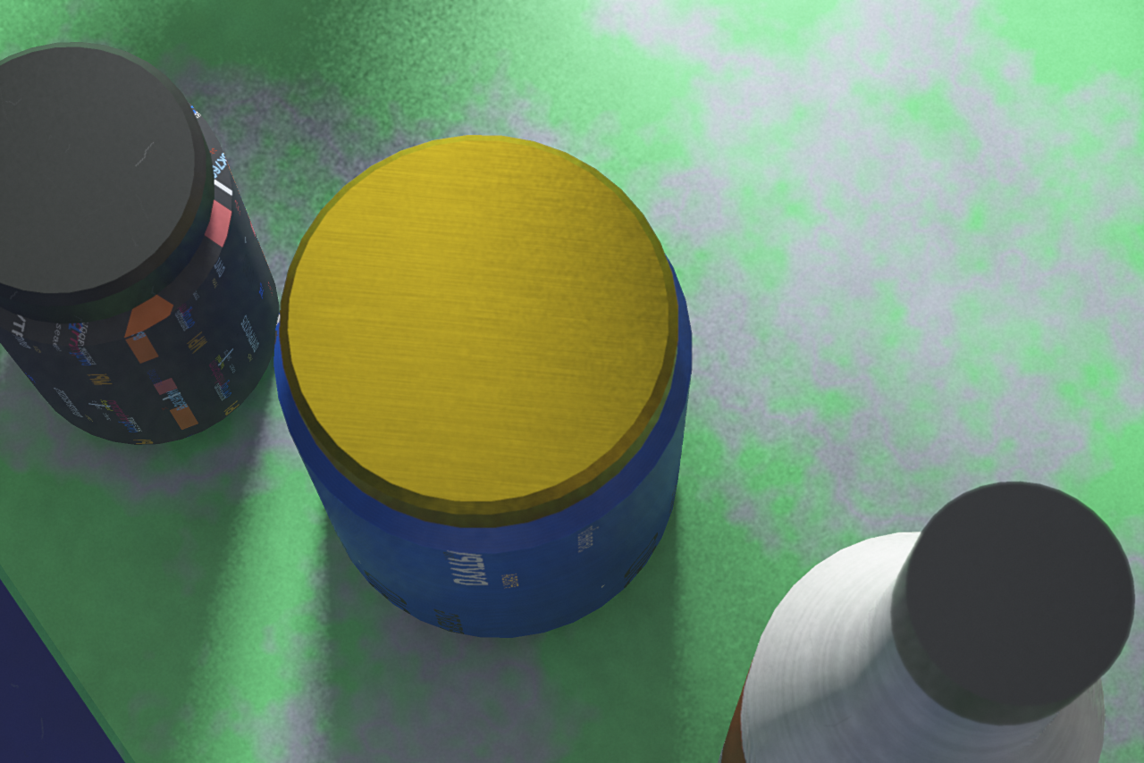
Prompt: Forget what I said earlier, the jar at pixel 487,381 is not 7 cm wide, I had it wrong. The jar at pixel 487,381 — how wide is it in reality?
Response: Something like 8 cm.

